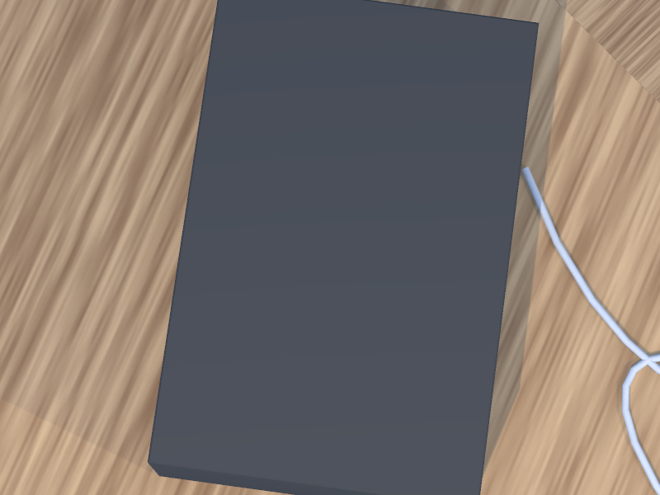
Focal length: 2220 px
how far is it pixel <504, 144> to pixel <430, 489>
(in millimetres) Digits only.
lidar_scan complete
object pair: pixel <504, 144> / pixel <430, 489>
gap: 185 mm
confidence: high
185
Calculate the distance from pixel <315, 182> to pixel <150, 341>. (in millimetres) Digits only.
150
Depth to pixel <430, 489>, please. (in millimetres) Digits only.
1136
